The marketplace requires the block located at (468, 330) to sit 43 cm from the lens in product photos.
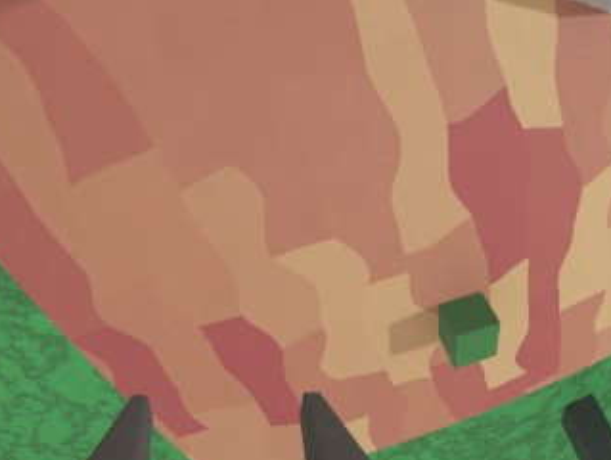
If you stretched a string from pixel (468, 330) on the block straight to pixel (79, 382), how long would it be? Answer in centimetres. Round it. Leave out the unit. 143
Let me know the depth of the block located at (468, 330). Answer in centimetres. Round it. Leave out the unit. 24
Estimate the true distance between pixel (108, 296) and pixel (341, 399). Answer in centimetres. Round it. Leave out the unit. 16
